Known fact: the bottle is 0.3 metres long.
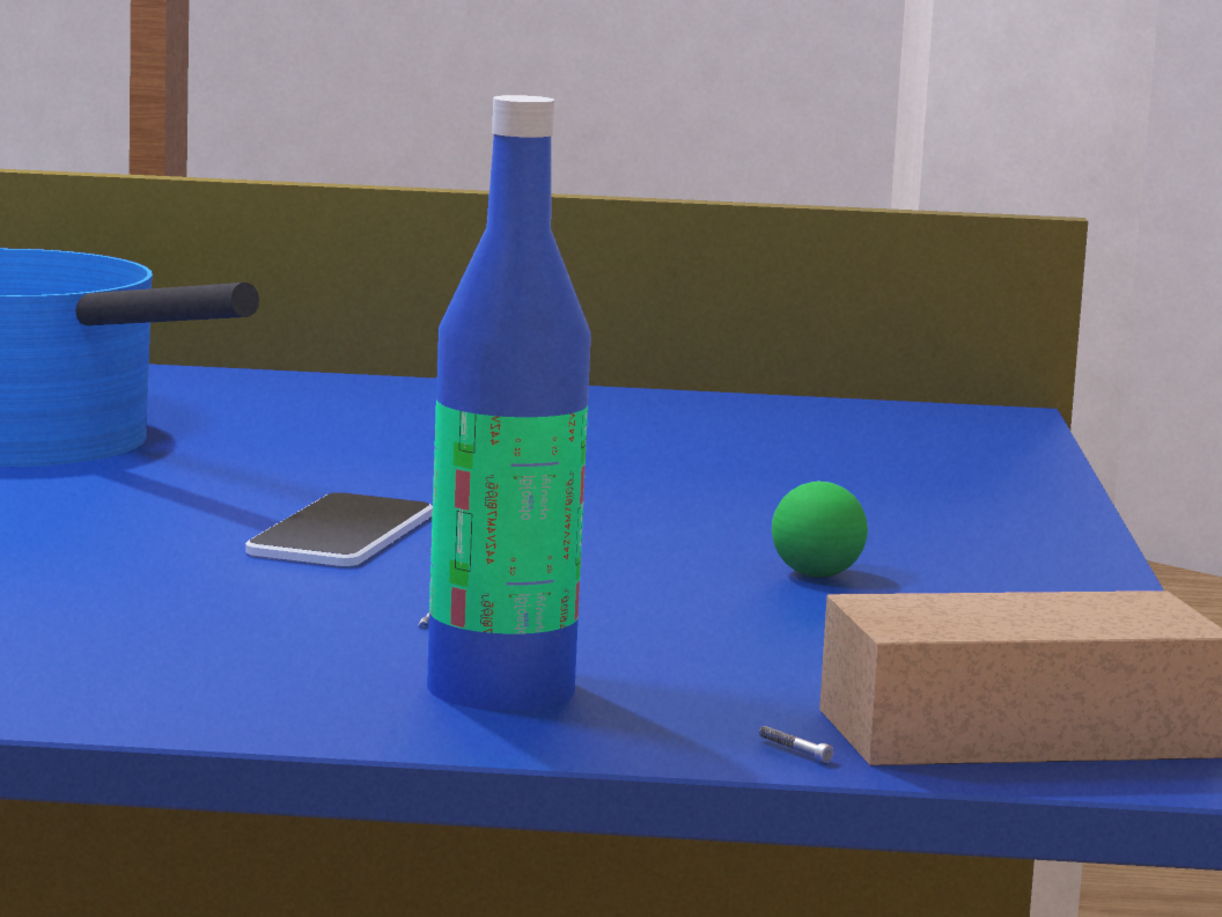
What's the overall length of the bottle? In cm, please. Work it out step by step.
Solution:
Physical size = 30.0 cm (as stated)
Answer: 30.0 cm
